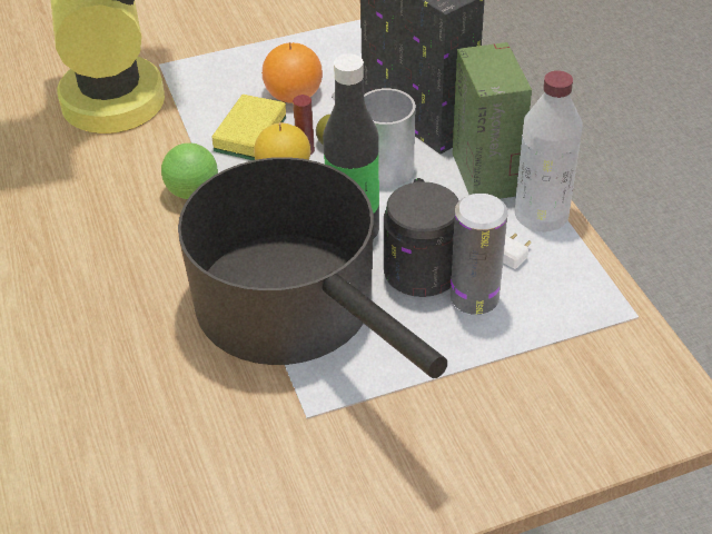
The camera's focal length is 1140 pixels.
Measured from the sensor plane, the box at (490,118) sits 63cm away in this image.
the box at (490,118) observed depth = 63cm
